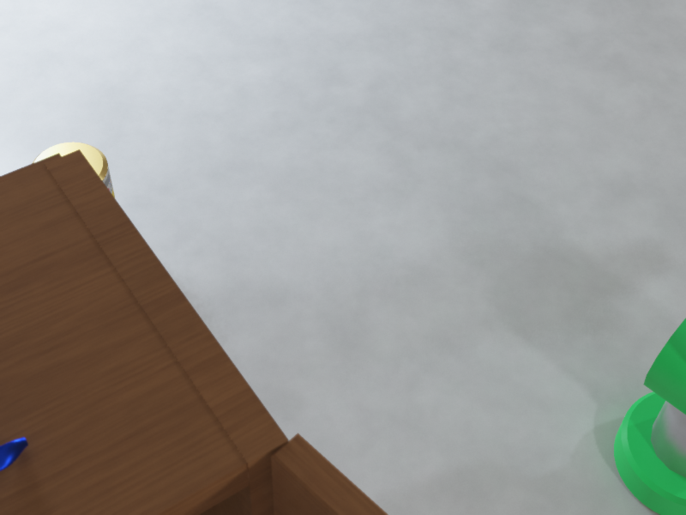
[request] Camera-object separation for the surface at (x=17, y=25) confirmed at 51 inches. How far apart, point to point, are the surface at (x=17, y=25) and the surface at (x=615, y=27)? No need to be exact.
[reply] ~31 inches
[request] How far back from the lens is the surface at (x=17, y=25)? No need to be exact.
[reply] 51 inches
